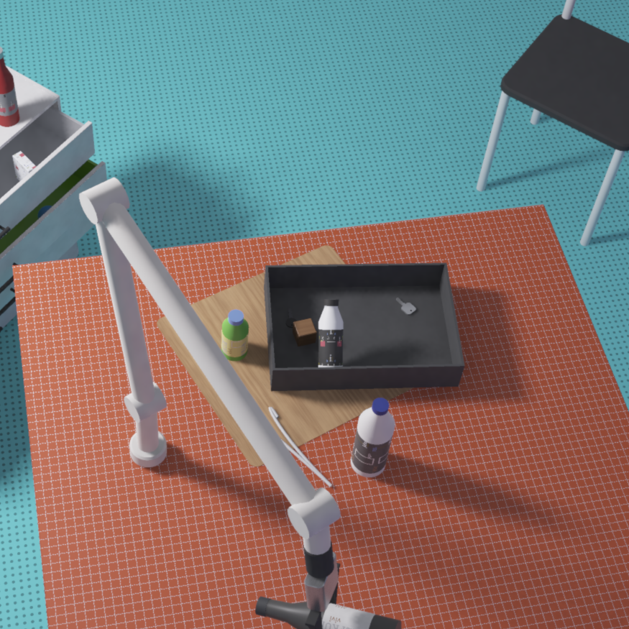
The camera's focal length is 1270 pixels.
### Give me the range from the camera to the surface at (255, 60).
It's 440 centimetres away.

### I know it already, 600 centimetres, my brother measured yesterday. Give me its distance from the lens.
It's 600 centimetres.

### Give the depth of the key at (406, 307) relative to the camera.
It's 363 centimetres away.

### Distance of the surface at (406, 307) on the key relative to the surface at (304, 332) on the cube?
It comes to 33 centimetres.

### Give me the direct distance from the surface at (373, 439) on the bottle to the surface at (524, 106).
Straight line: 320 centimetres.

